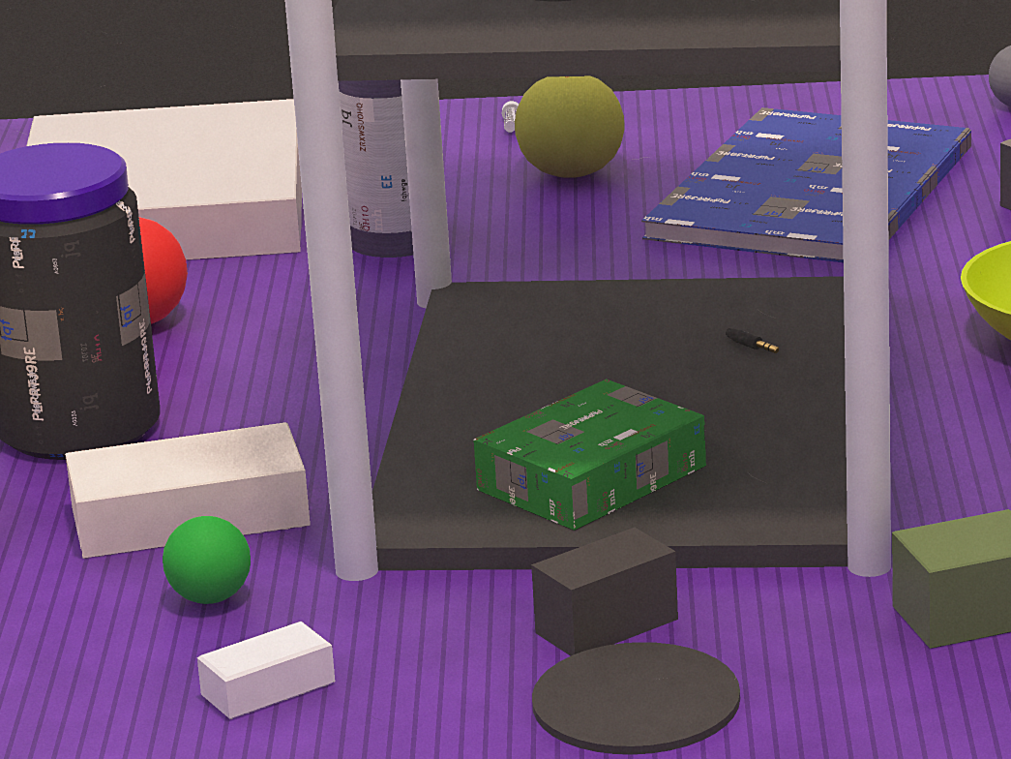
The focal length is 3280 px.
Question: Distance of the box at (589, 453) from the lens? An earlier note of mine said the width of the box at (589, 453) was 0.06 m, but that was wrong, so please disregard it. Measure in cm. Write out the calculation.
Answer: True size ≈ 10.2 cm
Endpoints: (495, 497), (688, 410)
Apparent size = √((688 - 495)² + (497 - 410)²) = 212 px
Depth = focal length · true size / apparent size = 3280 · 10.2 / 212 = 157.8 cm
